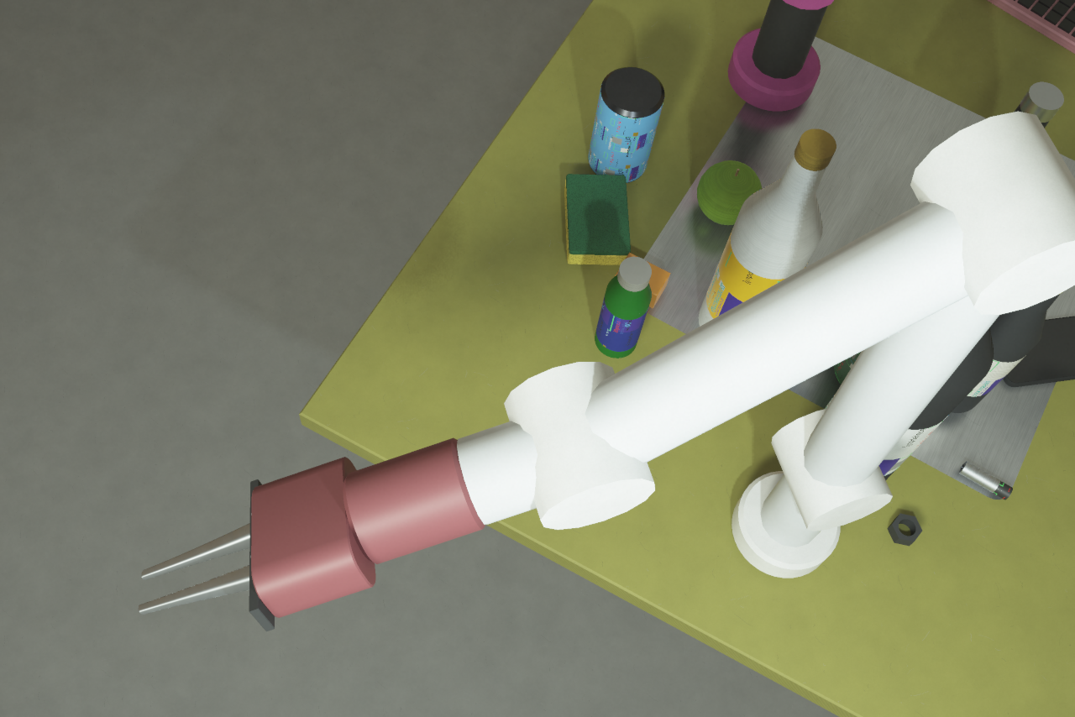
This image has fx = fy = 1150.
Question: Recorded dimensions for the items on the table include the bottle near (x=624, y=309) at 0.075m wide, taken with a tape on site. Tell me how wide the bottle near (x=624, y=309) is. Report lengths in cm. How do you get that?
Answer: Real size ≈ 7.5 cm (as stated)
No estimate is needed, so the answer is 7.5 cm.
